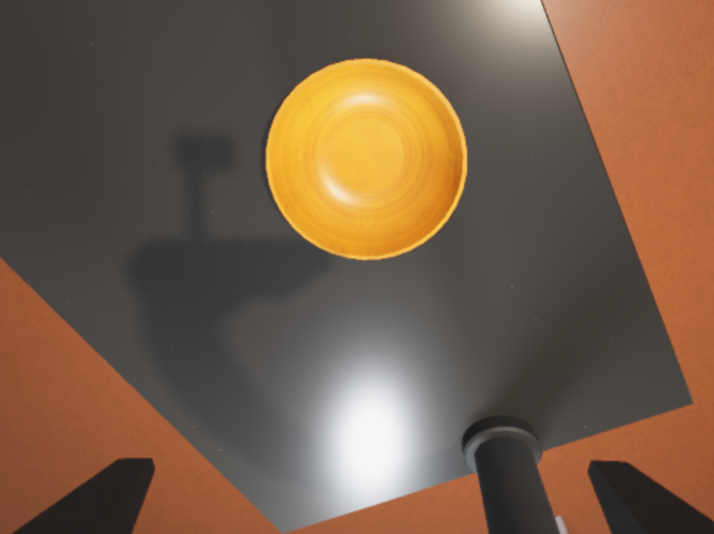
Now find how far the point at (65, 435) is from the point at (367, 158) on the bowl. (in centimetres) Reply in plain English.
~210.2 cm

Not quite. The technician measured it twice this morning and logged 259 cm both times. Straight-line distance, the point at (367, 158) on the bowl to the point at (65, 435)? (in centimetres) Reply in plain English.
I'll go with the given 259 cm.

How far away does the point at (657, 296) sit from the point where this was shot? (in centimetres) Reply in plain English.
It's 167.6 cm away.

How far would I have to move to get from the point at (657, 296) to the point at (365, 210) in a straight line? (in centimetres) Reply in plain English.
I get 164.5 cm.

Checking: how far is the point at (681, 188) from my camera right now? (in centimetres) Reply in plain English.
The depth is 148.9 cm.

